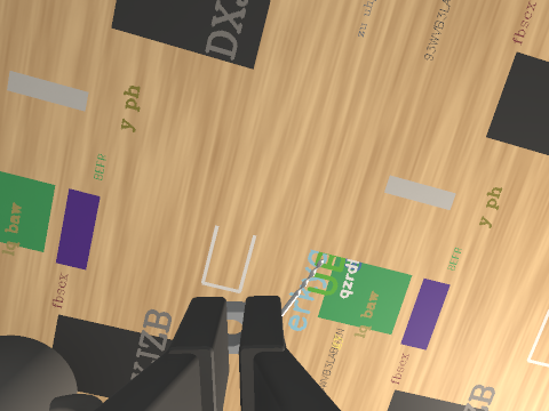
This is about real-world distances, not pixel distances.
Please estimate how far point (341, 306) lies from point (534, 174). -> 136mm
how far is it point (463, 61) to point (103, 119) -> 198mm
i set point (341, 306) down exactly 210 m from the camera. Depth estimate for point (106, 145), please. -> 191mm
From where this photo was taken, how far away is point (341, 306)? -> About 212mm, going by the photo. Is 210 m a typo?
